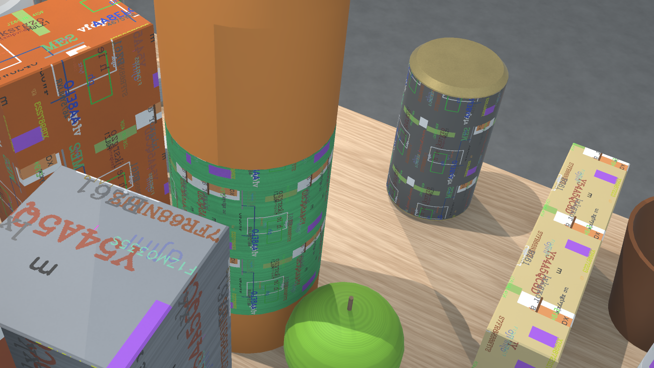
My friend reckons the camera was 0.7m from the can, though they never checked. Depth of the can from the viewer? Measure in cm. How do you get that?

True size ≈ 13.2 cm
Edges: (413, 216), (467, 40)
Size in the image = √((467 − 413)² + (216 − 40)²) = 184 px
Focal length ≈ 740 px
Distance = focal length × true size / size in the image = 740 × 13.2 / 184 = 53.1 cm
